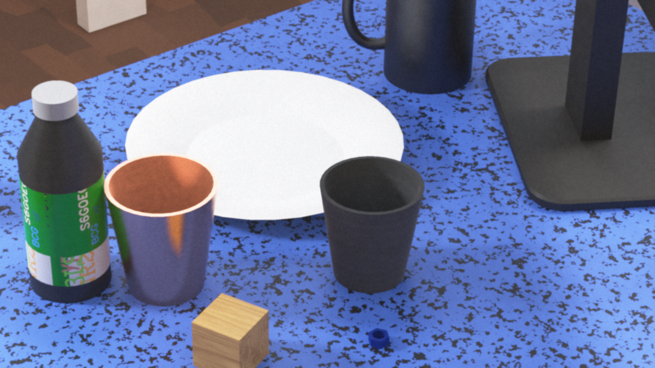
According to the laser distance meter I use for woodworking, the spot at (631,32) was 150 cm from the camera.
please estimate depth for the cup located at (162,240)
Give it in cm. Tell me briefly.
The z-distance from the camera to the cup located at (162,240) is 113 cm.

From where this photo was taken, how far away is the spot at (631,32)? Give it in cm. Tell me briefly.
The spot at (631,32) has a depth from the camera of 150 cm.

